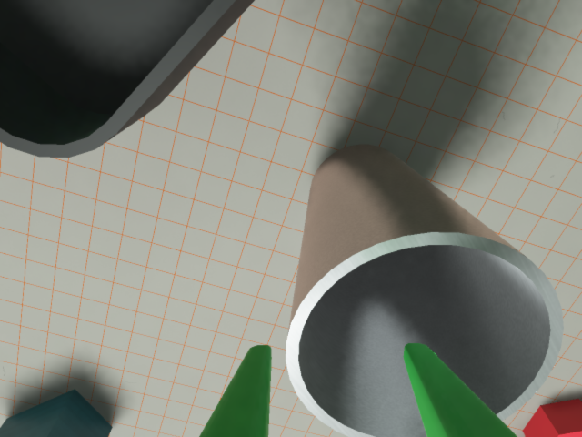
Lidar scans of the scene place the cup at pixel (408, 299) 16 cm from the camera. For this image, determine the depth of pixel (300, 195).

19.9 cm

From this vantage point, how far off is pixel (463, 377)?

12.6 cm

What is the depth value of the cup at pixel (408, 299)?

16 cm

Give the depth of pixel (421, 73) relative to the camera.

17.6 cm

